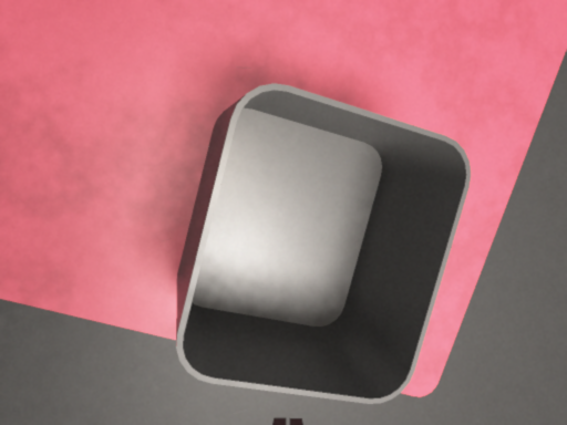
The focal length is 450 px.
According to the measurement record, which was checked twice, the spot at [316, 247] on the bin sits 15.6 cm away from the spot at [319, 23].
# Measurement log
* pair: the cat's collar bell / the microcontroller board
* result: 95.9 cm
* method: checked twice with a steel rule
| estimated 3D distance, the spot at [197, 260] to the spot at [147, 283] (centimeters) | 11.5 |
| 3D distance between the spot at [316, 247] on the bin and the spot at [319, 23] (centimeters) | 15.6 |
